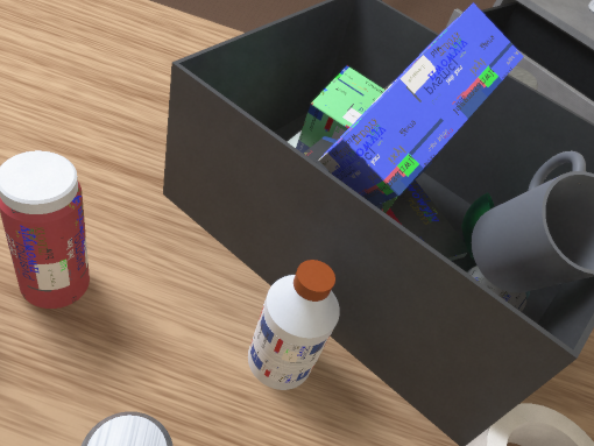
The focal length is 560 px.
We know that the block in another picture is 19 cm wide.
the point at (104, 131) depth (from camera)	66.8 cm
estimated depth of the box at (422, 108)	48.4 cm
